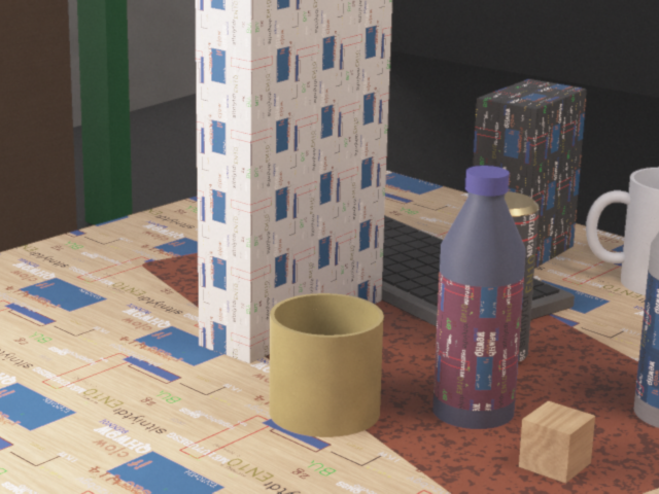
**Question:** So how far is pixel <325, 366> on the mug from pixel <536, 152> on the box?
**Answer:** 0.395 m.

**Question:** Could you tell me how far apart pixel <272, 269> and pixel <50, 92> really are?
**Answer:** 1.783 m.

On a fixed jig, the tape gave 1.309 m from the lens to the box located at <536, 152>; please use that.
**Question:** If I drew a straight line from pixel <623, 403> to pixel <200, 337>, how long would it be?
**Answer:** 0.335 m.

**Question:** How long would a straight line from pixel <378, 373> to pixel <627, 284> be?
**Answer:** 0.362 m.

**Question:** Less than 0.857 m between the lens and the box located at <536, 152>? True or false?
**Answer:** False.

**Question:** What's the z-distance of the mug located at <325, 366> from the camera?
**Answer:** 1.015 m.

